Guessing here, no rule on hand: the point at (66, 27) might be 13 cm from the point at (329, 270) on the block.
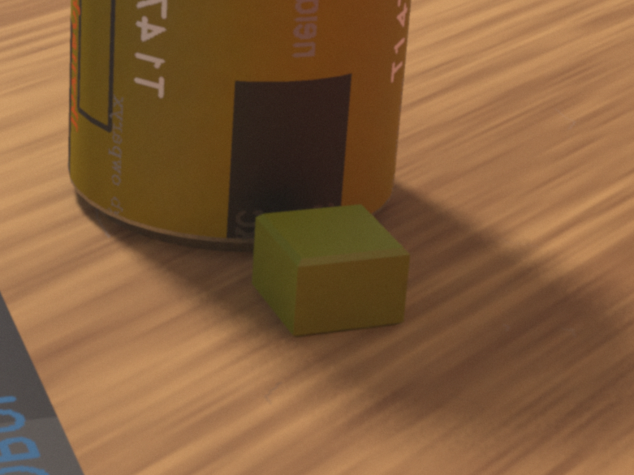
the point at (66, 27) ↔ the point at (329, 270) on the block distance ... 19 cm
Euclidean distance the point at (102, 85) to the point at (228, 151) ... 3 cm
